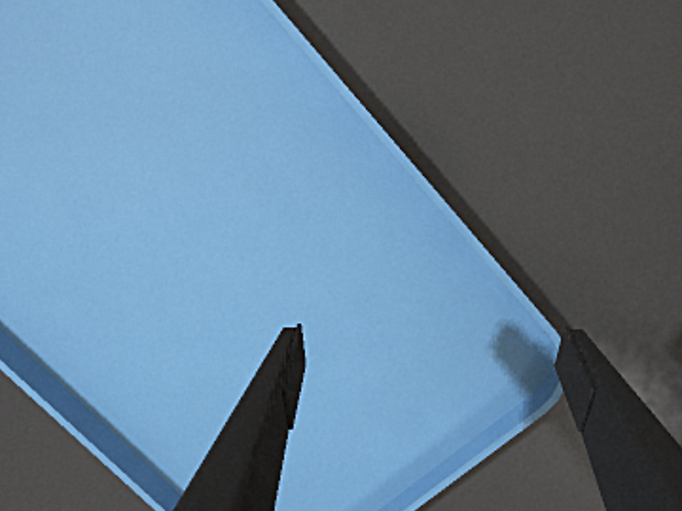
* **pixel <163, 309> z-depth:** 21.6 cm
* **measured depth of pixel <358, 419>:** 21.6 cm
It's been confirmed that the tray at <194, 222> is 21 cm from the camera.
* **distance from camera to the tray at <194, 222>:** 21 cm
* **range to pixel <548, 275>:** 19.9 cm
